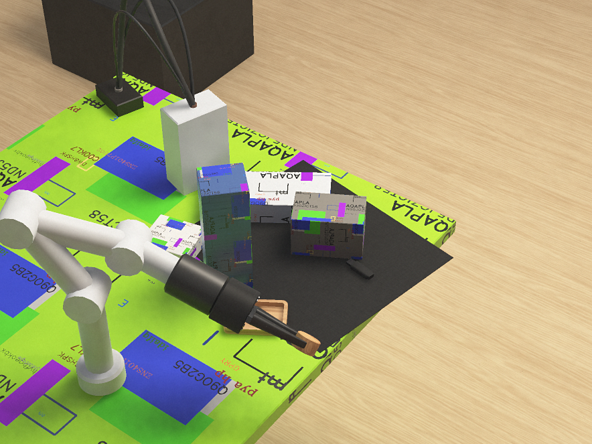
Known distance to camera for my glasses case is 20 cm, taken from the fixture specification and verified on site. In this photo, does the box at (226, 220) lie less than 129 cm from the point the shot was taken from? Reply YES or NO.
NO

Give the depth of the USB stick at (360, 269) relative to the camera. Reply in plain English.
Roughly 181 cm.

